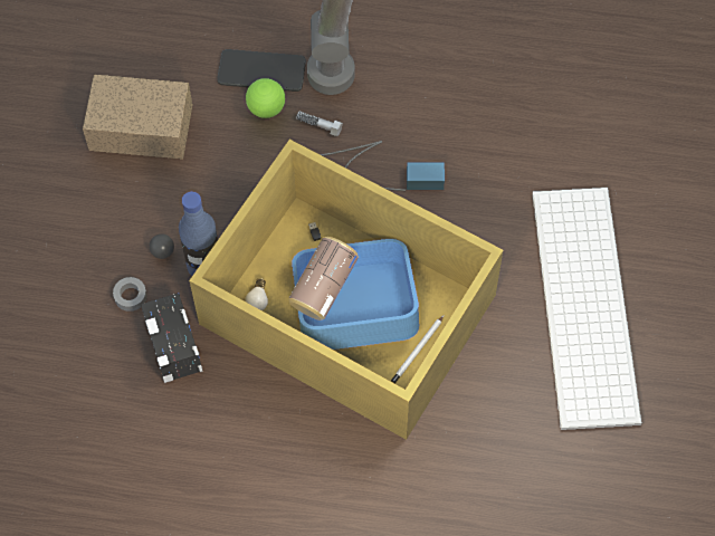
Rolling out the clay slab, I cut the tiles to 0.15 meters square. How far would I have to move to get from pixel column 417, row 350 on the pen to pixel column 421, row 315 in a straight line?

~0.07 meters

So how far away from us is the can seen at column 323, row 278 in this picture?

It's roughly 2.63 meters from the lens.

